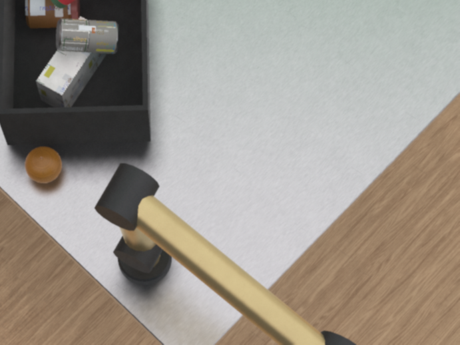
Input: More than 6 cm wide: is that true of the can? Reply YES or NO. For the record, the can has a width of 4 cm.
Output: NO
